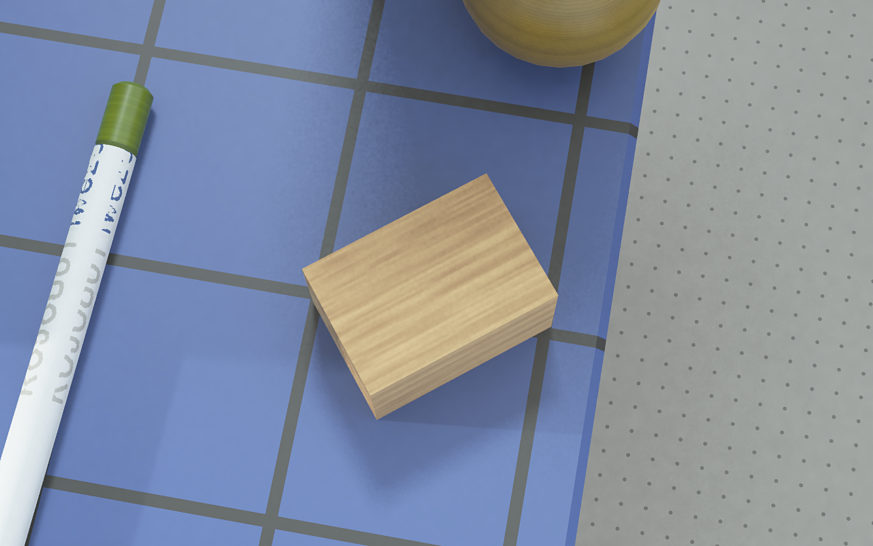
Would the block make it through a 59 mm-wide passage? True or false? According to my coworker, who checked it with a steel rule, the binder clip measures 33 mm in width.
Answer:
True.
